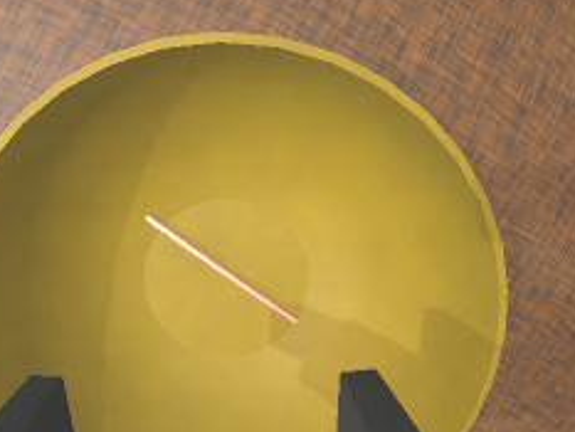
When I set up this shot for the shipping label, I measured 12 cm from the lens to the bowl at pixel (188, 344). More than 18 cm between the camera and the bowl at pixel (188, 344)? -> no
